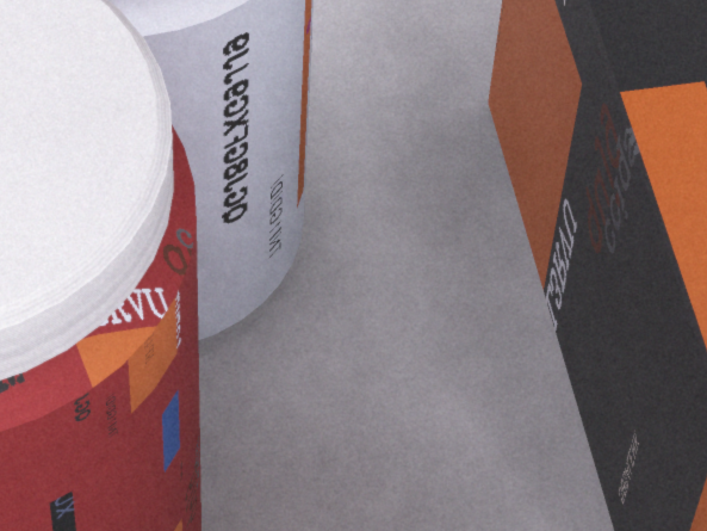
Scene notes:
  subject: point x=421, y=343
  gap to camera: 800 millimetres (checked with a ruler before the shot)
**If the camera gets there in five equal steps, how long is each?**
160 millimetres

